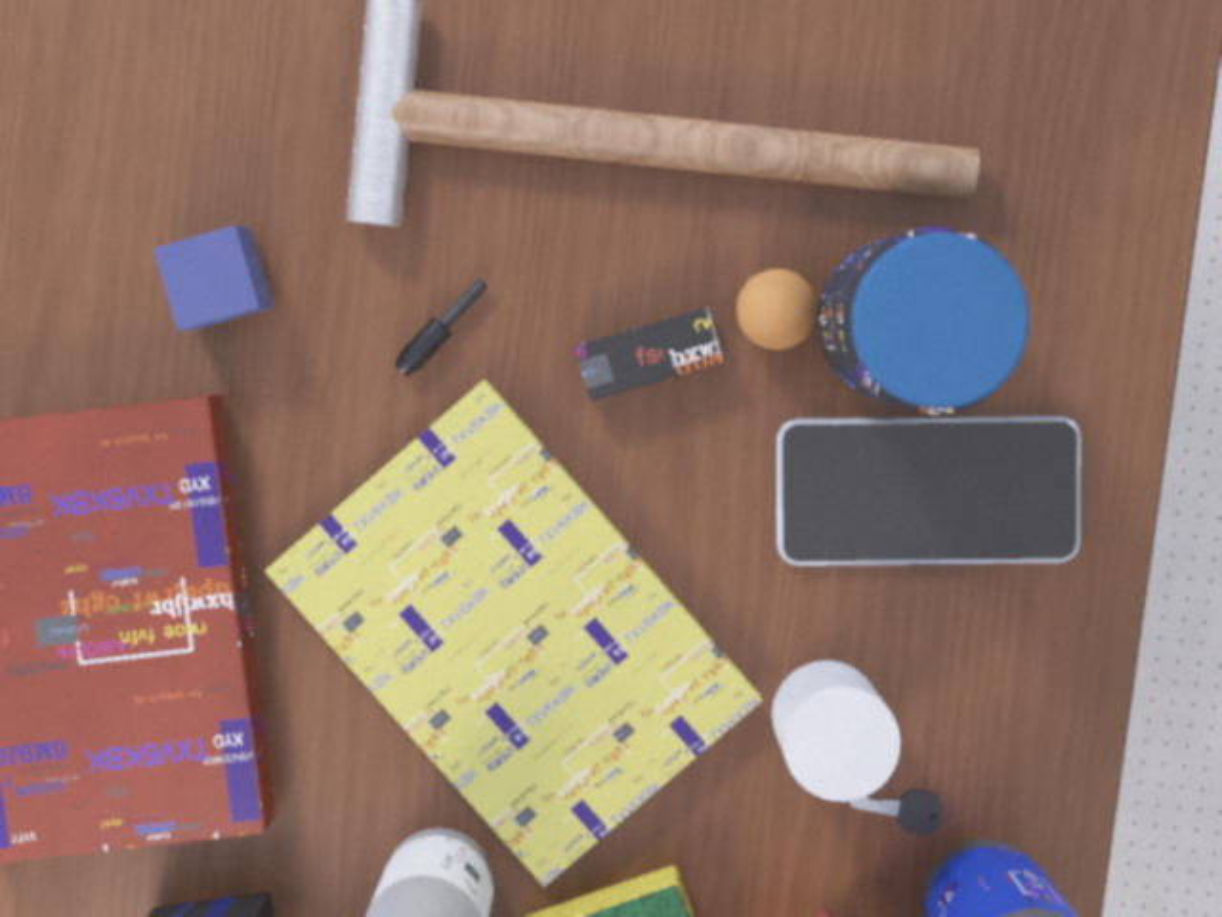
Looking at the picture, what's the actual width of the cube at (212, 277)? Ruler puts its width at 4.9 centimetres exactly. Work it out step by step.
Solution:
Physical span ≈ 4.9 cm (from the question)
Answer: 4.9 cm
